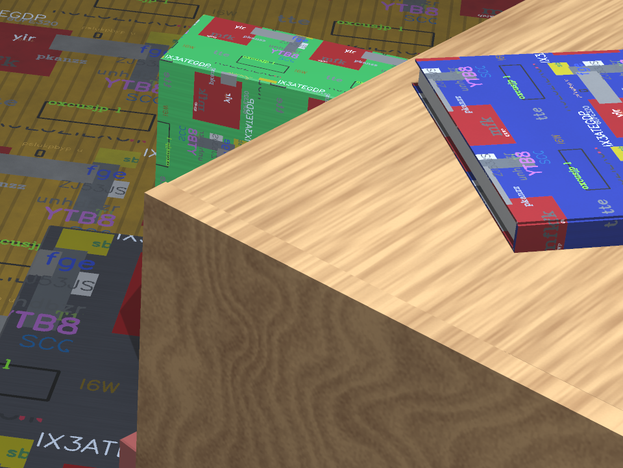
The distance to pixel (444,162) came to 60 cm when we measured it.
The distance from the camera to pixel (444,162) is 60 cm.
